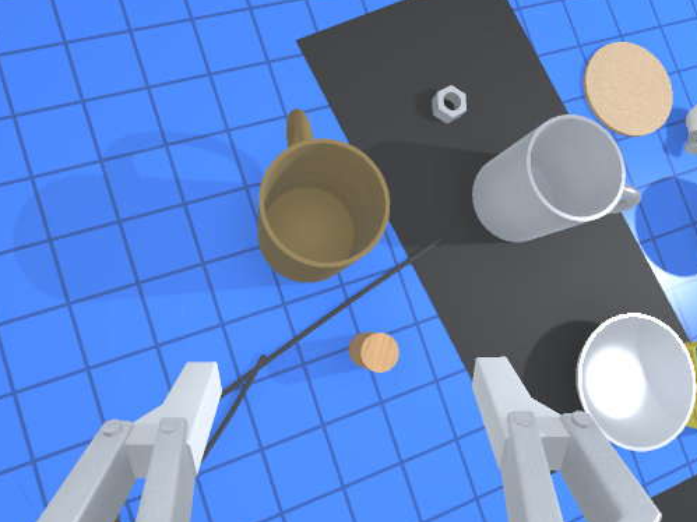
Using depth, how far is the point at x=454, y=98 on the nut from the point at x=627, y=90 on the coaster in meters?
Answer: 0.181 metres
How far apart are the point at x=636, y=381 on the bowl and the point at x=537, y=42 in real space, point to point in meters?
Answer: 0.323 metres
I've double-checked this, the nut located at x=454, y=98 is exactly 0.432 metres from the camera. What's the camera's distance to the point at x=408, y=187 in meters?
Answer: 0.42 metres
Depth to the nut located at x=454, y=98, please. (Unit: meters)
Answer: 0.432 metres
